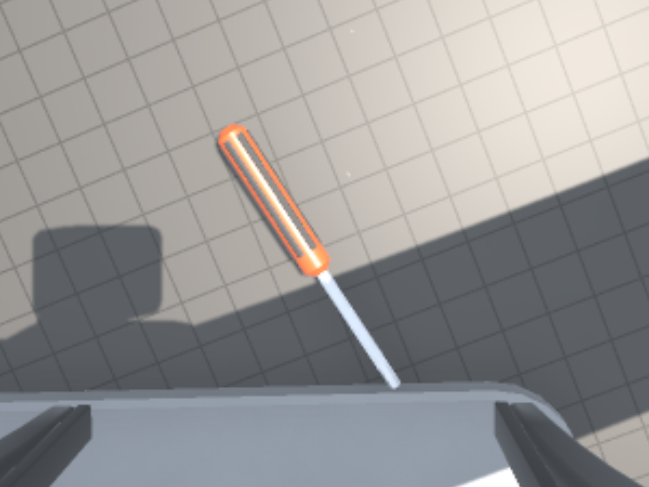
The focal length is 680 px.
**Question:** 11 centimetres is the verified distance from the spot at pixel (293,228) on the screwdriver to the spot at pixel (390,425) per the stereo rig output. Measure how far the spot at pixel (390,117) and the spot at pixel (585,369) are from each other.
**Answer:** 15.5 centimetres

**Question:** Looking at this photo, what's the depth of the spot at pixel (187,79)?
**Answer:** 32.7 centimetres

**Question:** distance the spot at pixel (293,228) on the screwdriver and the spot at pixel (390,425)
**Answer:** 11 centimetres

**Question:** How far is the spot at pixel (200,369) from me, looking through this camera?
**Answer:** 34.7 centimetres

